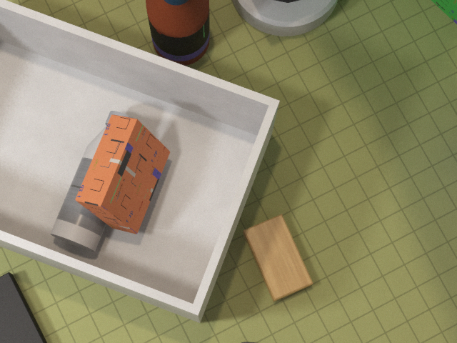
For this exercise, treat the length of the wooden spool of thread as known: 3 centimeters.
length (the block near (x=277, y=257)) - 7.3 centimeters
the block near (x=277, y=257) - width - 4.1 centimeters
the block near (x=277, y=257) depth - 92.2 centimeters
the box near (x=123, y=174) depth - 87.3 centimeters
